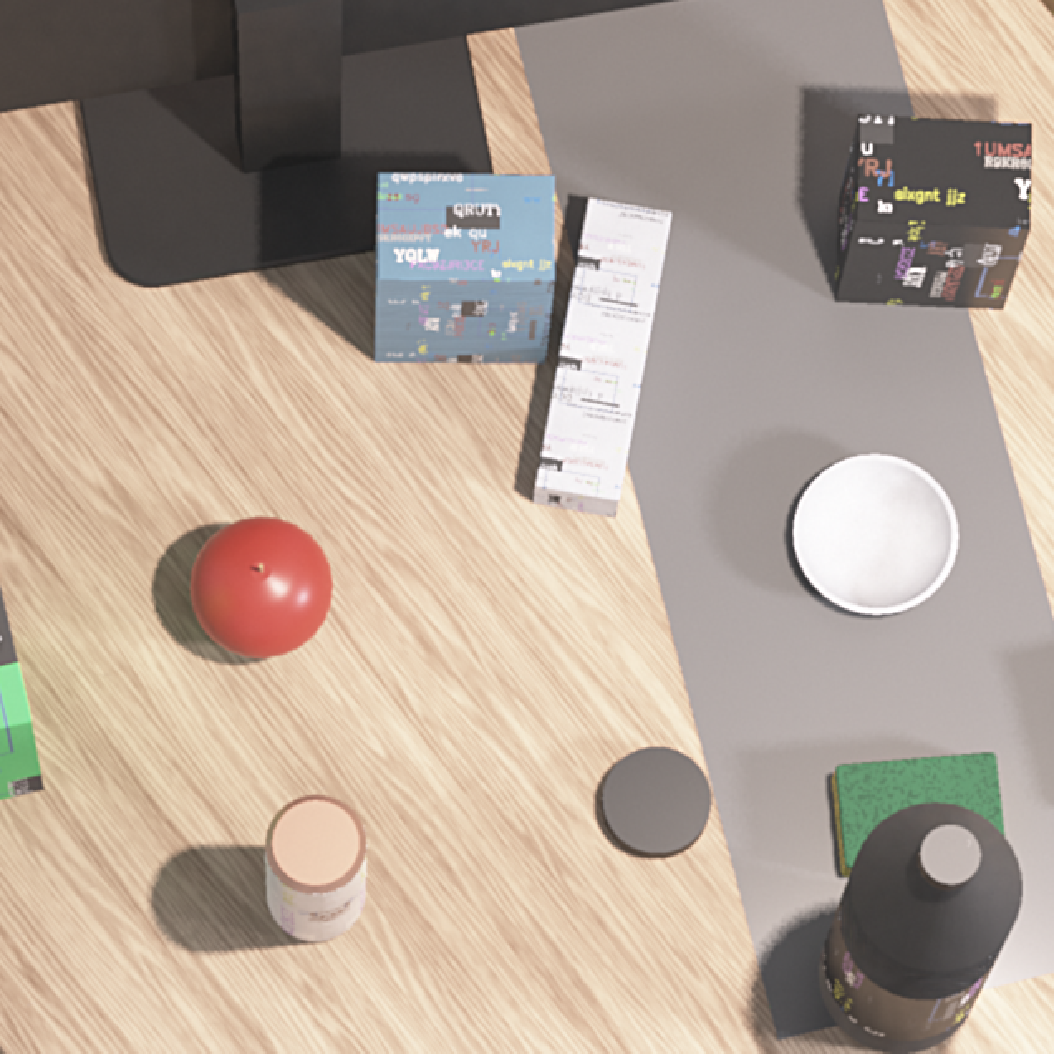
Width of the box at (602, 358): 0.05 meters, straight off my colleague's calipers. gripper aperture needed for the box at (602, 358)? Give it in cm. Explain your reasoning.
Physical span = 5.0 cm (from the question)
So the width is 5.0 cm.
